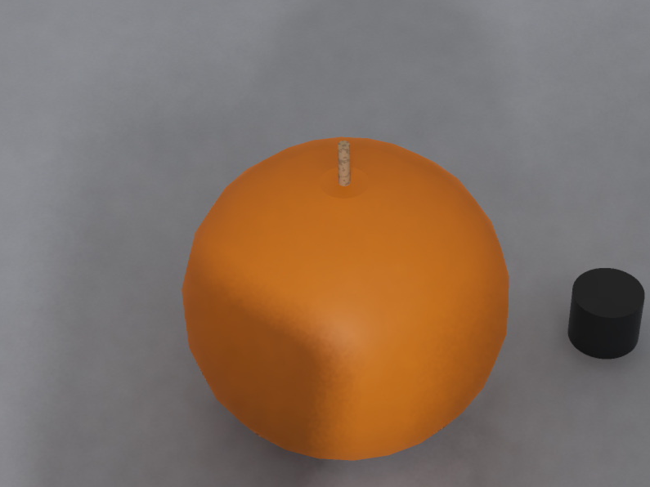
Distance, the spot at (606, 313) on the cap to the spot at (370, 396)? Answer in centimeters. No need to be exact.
Estimated: 8 centimetres.

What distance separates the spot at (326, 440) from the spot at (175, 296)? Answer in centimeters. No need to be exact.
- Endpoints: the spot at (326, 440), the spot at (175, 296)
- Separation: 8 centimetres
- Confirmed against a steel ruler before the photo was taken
8 centimetres

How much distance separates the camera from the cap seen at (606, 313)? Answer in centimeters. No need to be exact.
The camera is 36 centimetres from the cap seen at (606, 313).

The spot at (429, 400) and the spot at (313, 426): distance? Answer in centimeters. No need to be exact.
Straight line: 2 centimetres.

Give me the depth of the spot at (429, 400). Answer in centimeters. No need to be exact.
32 centimetres.

